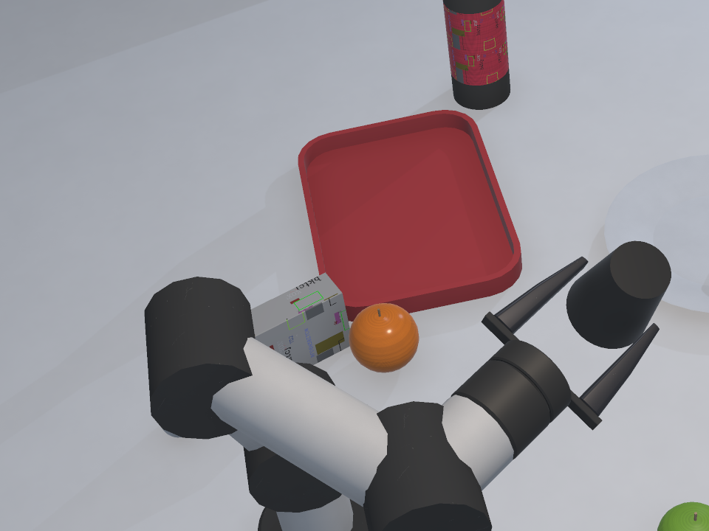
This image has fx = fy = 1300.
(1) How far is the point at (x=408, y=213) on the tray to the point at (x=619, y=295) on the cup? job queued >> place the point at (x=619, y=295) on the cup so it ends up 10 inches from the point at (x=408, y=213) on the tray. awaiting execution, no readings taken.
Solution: Estimated: 21.8 inches.
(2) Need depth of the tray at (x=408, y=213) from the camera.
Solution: That's 62 inches.
